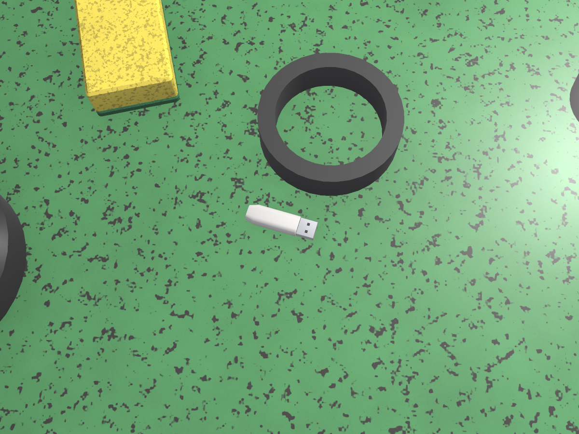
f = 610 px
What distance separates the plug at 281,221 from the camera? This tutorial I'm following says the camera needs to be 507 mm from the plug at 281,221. 403 mm.
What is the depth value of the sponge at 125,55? 423 mm.
